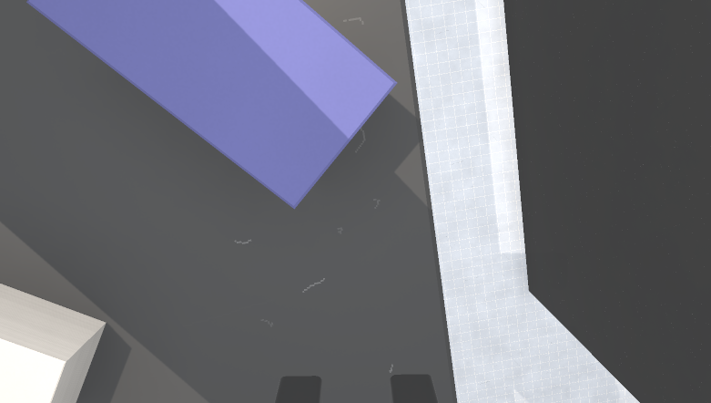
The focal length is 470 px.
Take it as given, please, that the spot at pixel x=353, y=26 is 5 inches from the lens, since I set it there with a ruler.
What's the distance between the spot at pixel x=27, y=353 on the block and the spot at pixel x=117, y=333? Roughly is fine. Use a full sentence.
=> Going straight from the spot at pixel x=27, y=353 on the block to the spot at pixel x=117, y=333 covers 1 inch.
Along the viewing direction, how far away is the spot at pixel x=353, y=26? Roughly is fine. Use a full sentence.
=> The camera is separated from the spot at pixel x=353, y=26 by 5 inches.
